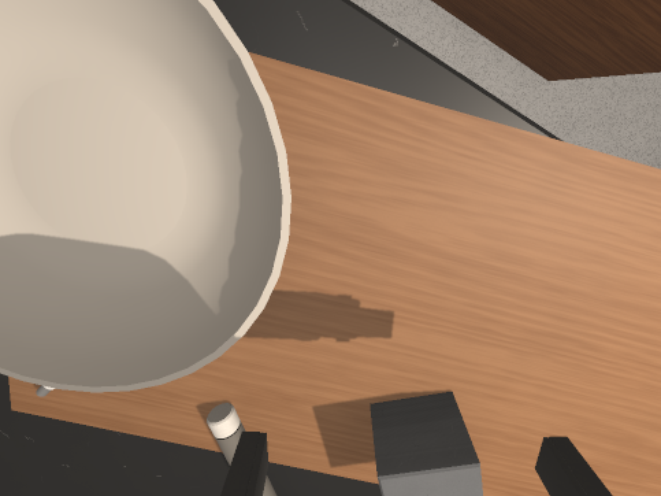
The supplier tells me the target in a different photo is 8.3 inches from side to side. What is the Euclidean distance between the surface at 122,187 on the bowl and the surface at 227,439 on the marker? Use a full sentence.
A straight line from the surface at 122,187 on the bowl to the surface at 227,439 on the marker would be 5.5 inches long.
